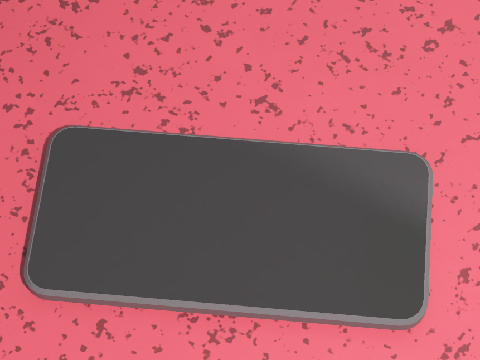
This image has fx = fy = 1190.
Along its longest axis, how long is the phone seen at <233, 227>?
About 6 inches.

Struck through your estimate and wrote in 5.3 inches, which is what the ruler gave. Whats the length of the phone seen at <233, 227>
5.3 inches.

